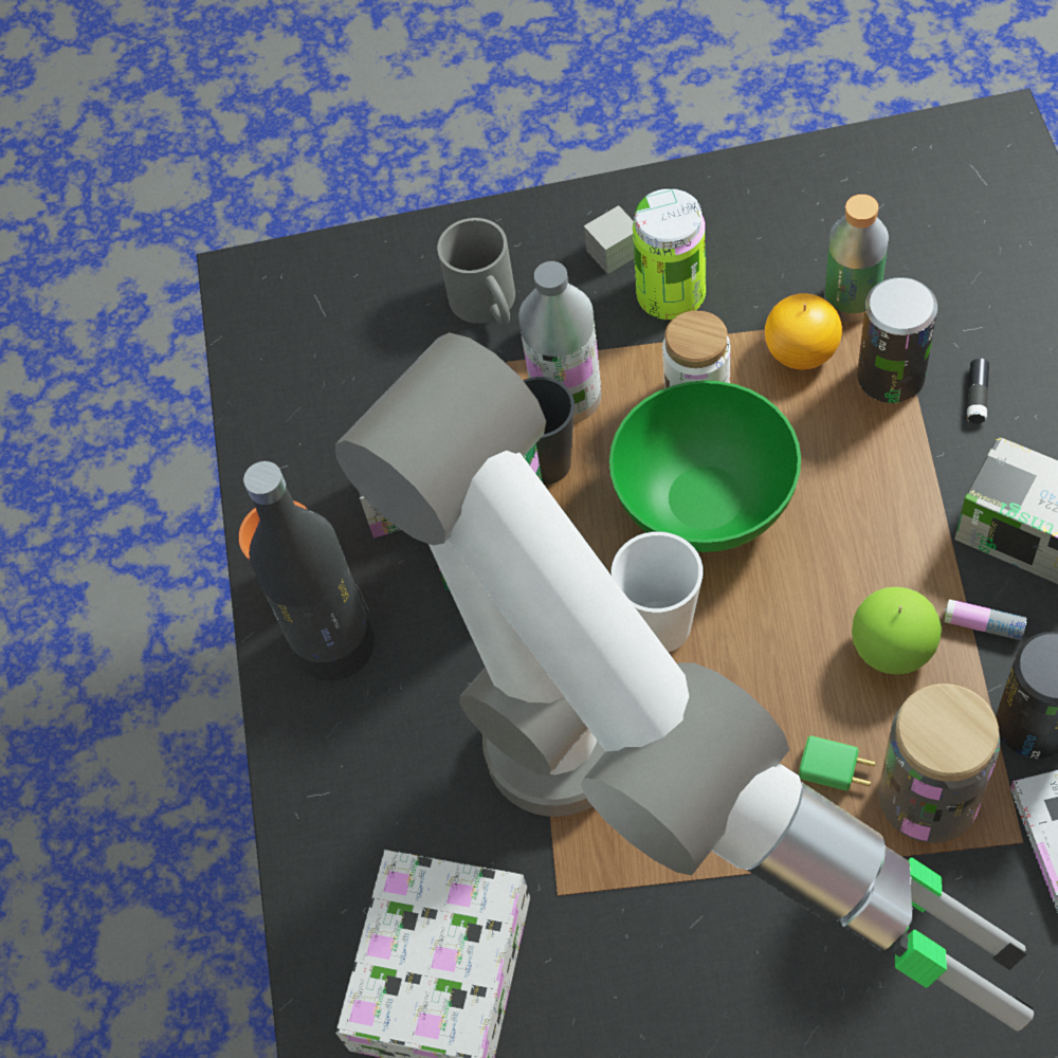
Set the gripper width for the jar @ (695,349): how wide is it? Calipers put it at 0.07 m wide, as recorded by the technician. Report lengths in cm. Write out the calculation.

Real size ≈ 7.0 cm (given)
So the width is 7.0 cm.
